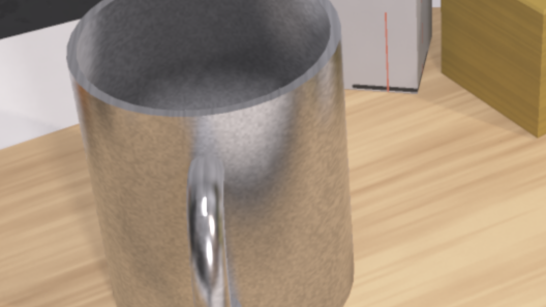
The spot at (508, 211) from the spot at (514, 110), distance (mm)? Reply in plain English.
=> ~51 millimeters
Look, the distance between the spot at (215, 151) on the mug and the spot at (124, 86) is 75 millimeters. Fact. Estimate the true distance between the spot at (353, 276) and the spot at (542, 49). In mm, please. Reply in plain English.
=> I get 108 millimeters.
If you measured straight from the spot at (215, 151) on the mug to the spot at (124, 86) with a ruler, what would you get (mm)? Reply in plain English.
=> I get 75 millimeters.
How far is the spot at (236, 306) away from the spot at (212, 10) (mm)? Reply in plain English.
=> Straight line: 98 millimeters.
